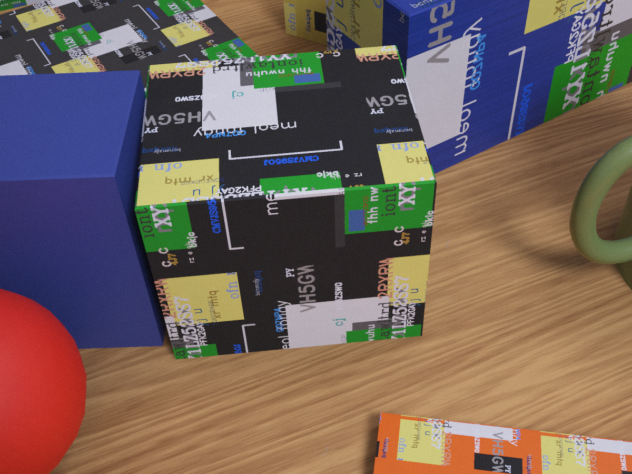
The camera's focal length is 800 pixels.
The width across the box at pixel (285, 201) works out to 103 mm.
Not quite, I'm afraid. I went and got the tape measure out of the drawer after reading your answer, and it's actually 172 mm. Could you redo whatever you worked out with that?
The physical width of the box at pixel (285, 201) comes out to 172 mm.
